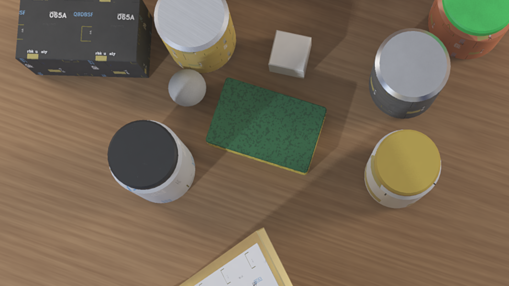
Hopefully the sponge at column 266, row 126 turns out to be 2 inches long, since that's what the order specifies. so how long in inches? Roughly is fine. It comes to about 4 inches.
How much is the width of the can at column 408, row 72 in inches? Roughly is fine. Maybe 3 inches.
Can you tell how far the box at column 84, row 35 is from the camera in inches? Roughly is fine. Its depth is about 40 inches.
